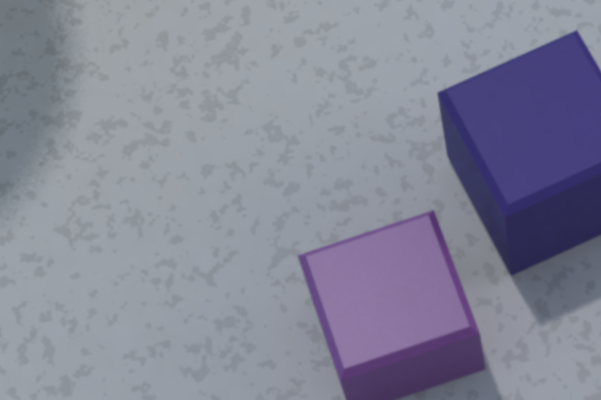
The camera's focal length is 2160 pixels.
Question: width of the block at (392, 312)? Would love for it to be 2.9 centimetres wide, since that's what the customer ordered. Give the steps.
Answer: Distance from the camera ≈ 31.5 cm
Edge pixels: (324, 335), (462, 288)
Apparent span = √((462 - 324)² + (335 - 288)²) = 146 px
Actual span = distance from the camera × apparent span / focal length = 31.5 × 146 / 2160 = 2.1 cm
